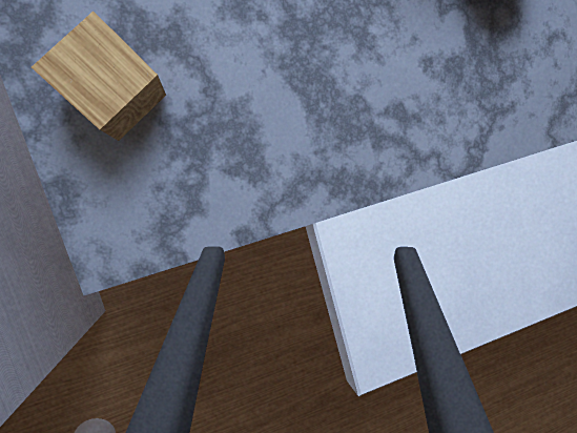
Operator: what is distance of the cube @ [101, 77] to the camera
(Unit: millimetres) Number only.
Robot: 200
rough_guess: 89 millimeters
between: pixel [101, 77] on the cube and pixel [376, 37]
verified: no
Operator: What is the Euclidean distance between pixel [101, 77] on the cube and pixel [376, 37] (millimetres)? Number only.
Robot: 183
